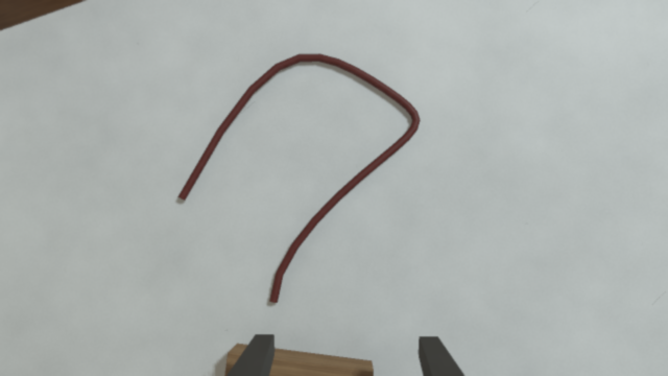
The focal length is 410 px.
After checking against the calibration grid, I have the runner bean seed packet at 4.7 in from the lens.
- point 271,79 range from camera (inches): 8.6
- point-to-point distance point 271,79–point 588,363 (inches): 8.3
